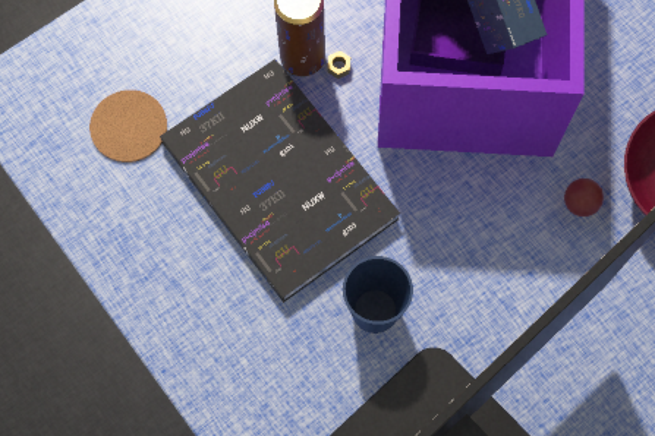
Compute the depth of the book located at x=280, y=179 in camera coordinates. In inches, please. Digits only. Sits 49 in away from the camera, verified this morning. 49
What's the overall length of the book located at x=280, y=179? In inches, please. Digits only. 9.3
